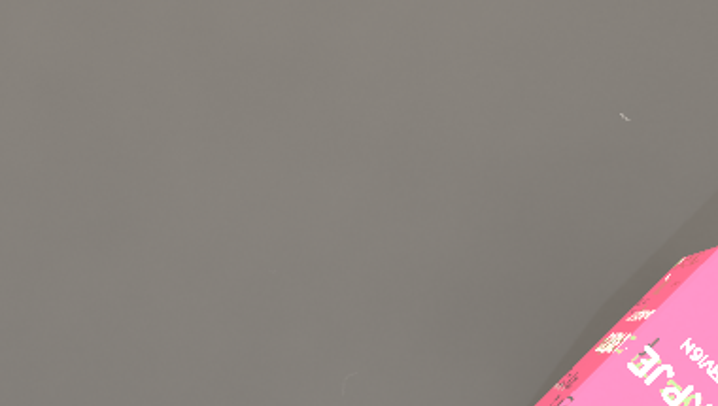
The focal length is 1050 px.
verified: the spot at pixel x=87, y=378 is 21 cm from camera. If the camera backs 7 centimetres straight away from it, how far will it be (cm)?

28 centimetres

